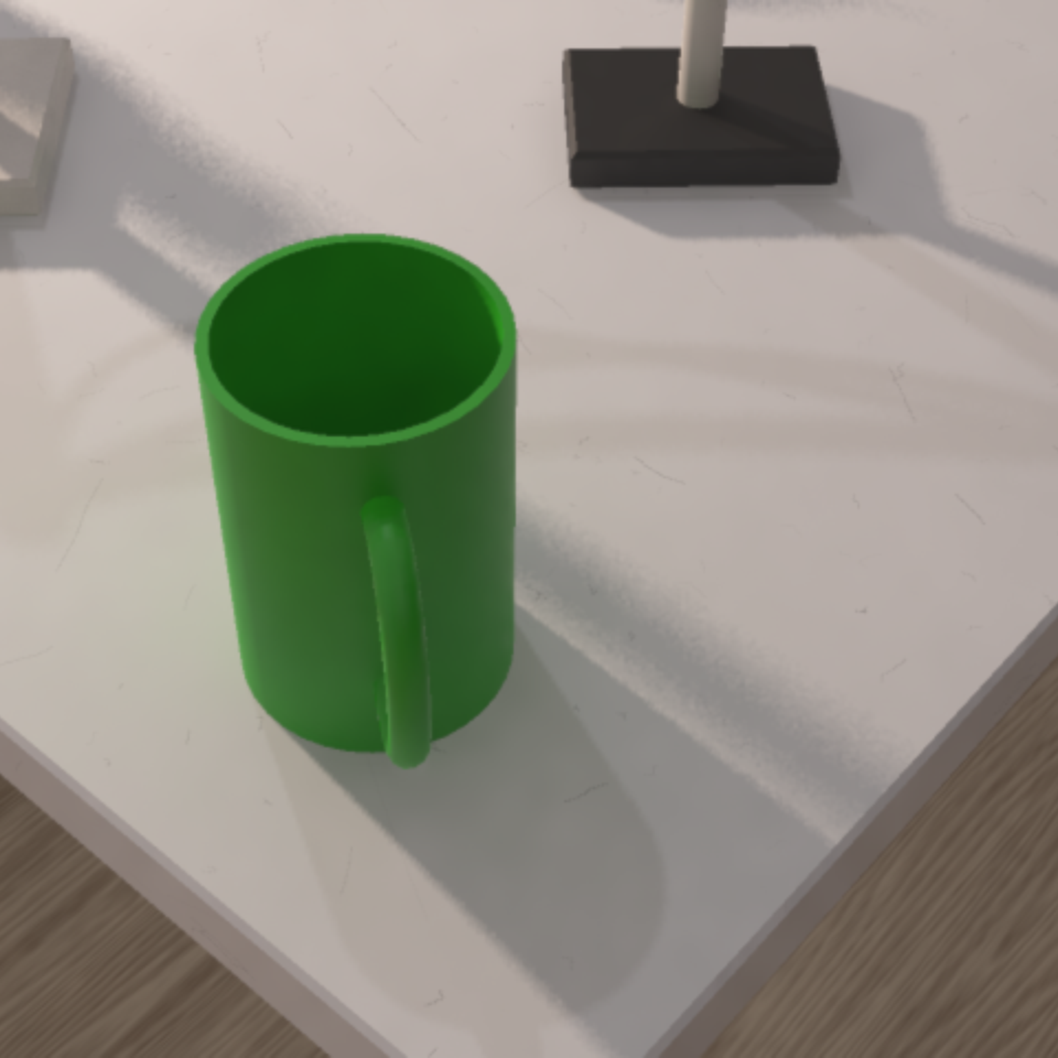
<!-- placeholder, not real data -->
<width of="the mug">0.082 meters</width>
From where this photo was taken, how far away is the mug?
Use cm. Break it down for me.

Real size ≈ 7.0 cm
Opposite edges: (217, 501), (514, 501)
Size in pixels = 514 - 217 = 297 px
Focal length ≈ 1950 px
Depth = focal length * real size / size in pixels = 1950 * 7.0 / 297 = 46.0 cm
